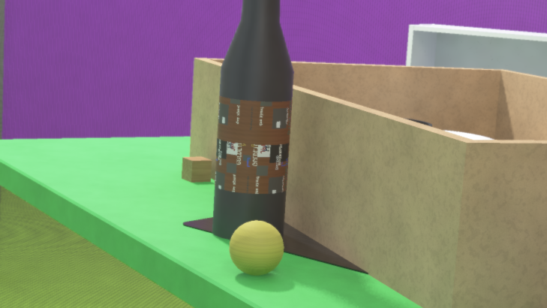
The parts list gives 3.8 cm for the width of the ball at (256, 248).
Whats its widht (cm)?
3.8 cm
